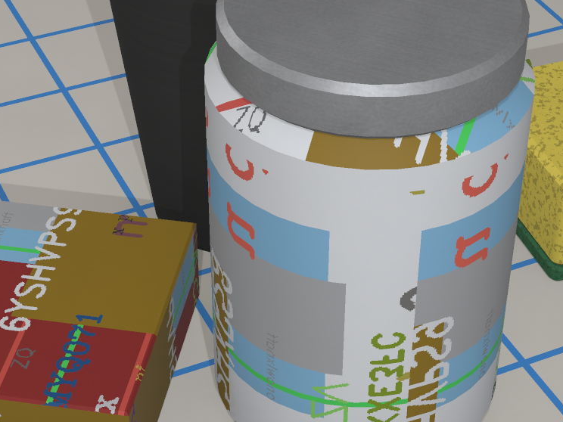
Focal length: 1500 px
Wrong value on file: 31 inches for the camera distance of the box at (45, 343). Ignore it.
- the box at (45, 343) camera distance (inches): 16
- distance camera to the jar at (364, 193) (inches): 14
